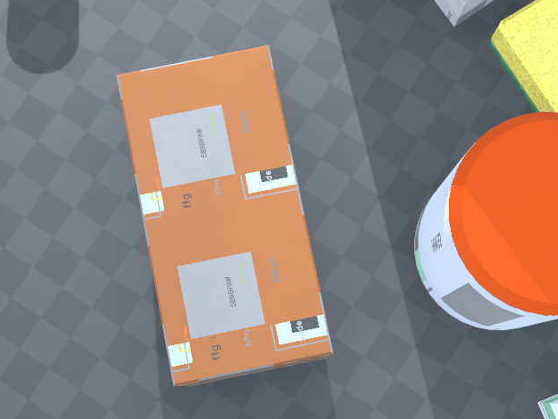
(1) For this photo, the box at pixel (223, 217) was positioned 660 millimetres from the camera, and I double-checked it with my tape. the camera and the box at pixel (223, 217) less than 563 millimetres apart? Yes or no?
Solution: no
